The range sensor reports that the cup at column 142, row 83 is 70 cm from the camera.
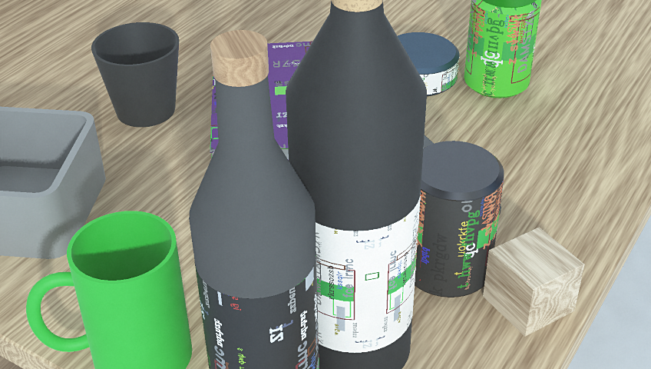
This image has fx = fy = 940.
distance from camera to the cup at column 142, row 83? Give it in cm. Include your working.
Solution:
Depth ≈ 70.0 cm (given)
Answer: 70.0 cm
